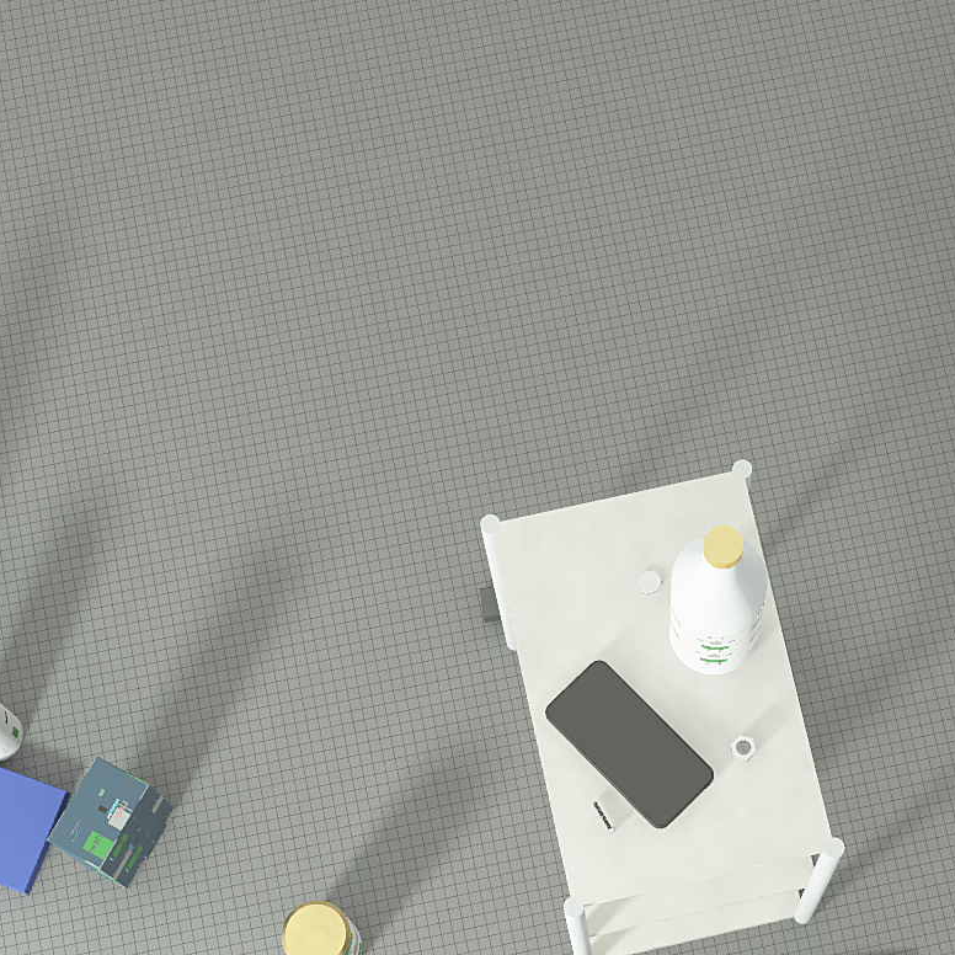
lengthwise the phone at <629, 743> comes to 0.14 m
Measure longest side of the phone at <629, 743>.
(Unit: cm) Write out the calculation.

Actual size ≈ 14.0 cm (given)
So the length is 14.0 cm.
